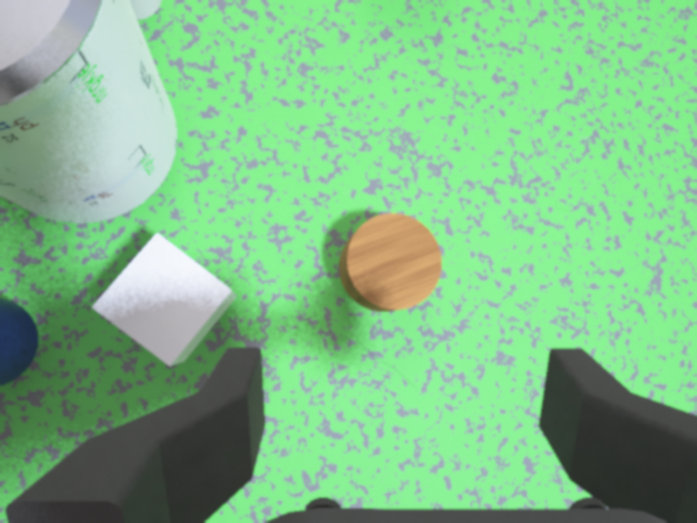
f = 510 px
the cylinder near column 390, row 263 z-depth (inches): 8.1
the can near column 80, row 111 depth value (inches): 5.1
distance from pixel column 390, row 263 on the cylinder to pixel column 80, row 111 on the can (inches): 4.7
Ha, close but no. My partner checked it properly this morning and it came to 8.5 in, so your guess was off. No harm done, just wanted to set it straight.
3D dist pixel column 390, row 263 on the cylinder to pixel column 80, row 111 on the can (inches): 8.5
